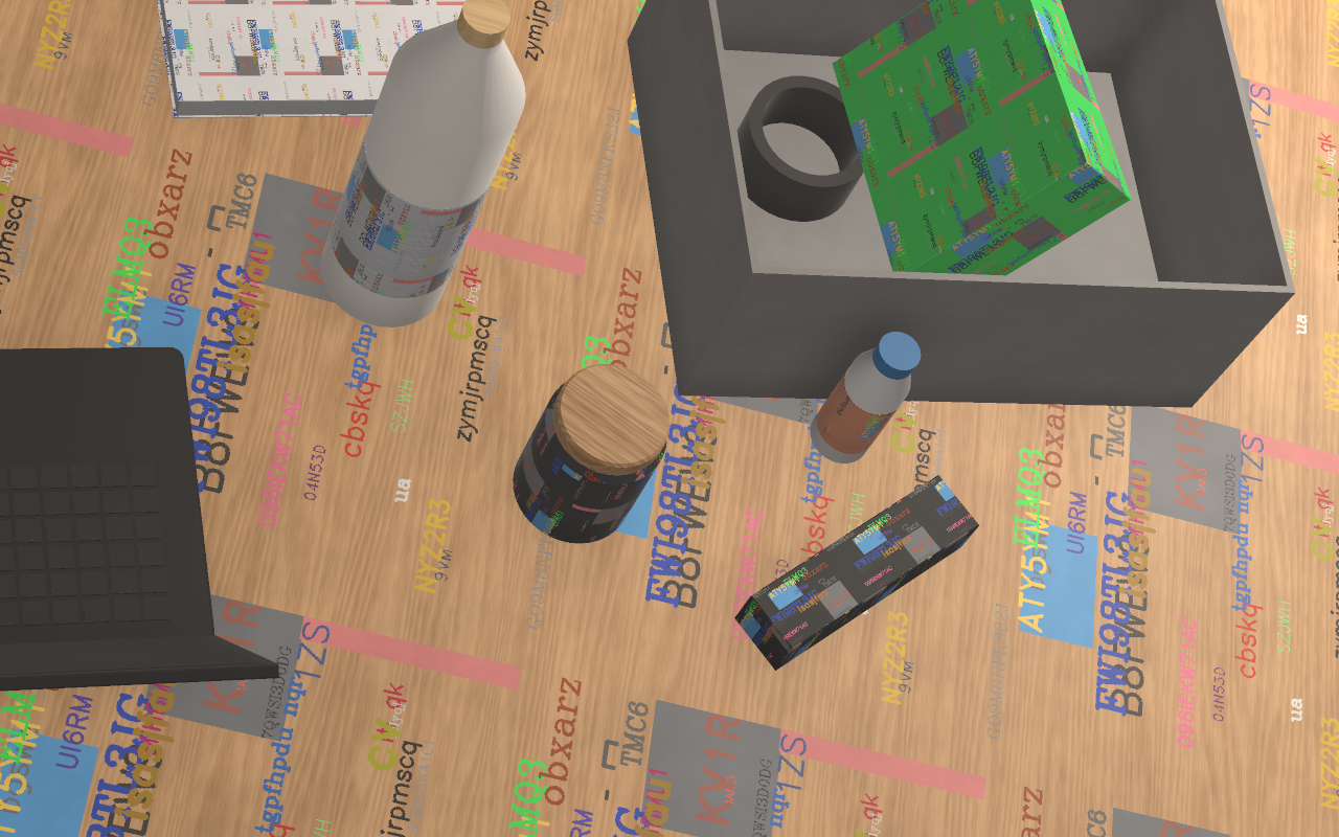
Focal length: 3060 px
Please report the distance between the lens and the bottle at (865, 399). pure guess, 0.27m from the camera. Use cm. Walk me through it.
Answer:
Actual span ≈ 4.3 cm
Opposite edges: (841, 378), (892, 414)
Apparent span = √((892 − 841)² + (414 − 378)²) = 62 px
Distance from the camera = focal length × actual span / apparent span = 3060 × 4.3 / 62 = 212.2 cm
